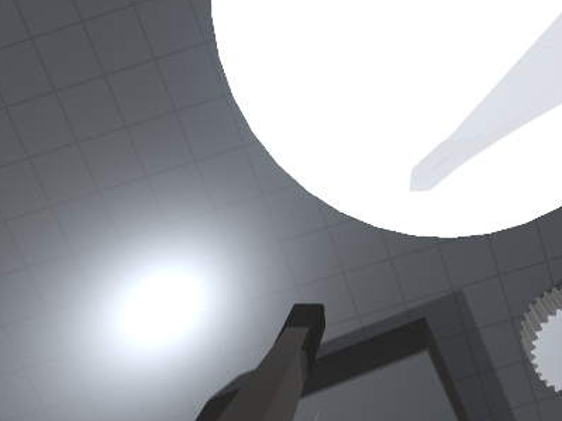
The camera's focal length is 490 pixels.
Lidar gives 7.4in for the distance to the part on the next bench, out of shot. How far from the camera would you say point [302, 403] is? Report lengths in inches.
Around 8in.
